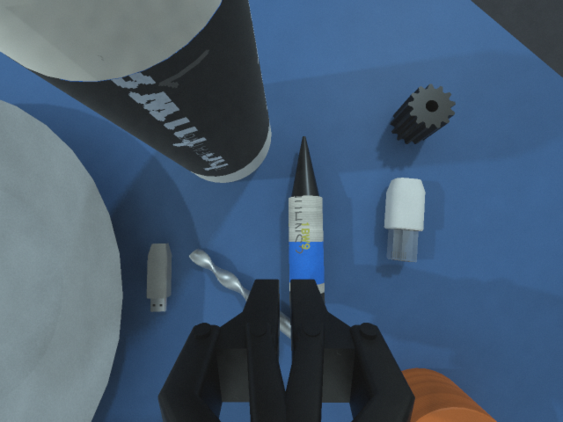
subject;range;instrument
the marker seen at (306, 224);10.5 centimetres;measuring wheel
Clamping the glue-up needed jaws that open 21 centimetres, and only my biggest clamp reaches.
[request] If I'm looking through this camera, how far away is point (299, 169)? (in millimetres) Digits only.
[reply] 112
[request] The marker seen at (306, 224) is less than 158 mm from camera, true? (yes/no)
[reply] yes
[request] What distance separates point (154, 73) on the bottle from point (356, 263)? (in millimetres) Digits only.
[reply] 108
